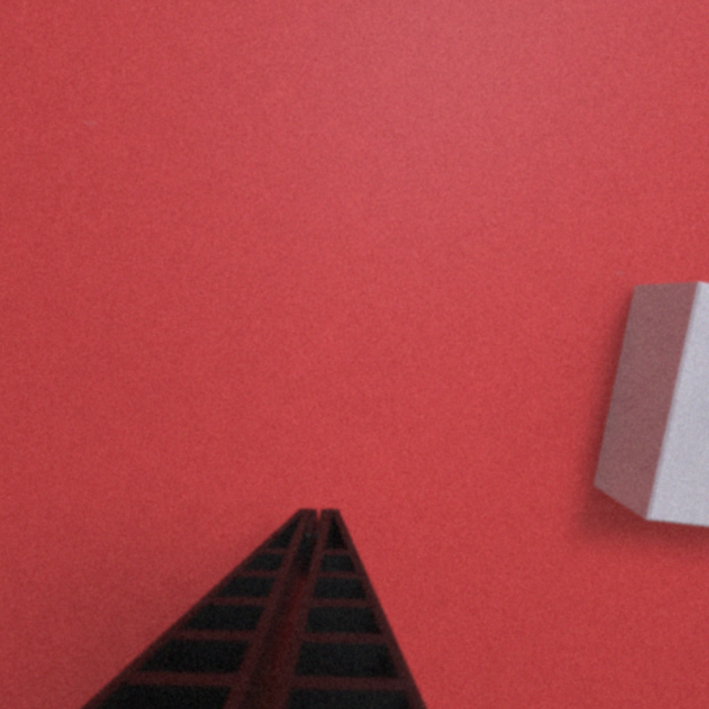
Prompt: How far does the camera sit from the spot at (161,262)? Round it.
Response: approx. 17 cm

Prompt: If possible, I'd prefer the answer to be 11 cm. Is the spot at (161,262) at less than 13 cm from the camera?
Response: no

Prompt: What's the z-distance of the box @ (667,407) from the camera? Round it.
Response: approx. 16 cm

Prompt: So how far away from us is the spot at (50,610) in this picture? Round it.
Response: approx. 18 cm

